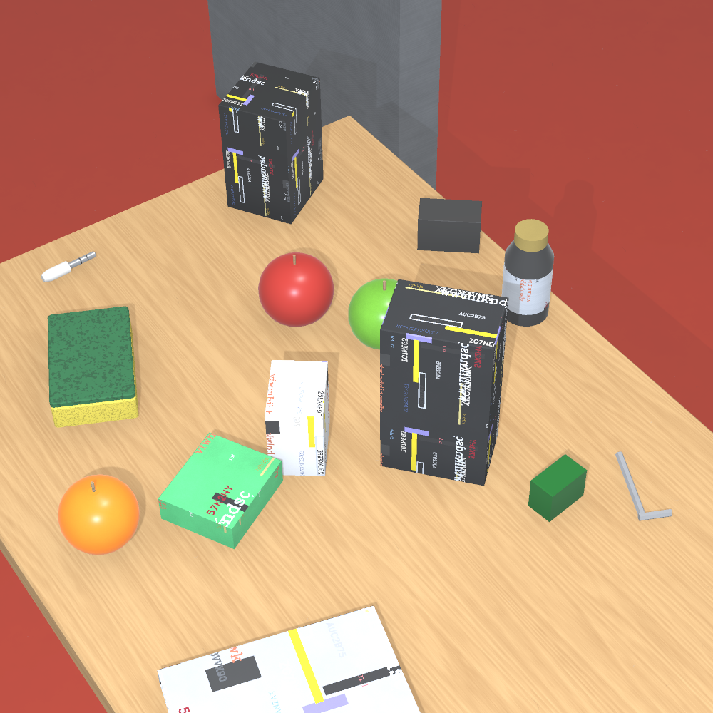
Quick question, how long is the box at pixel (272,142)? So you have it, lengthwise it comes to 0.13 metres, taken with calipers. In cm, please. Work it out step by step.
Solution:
Real span ≈ 13.0 cm (as stated)
There's nothing to calculate: the length is 13.0 cm.
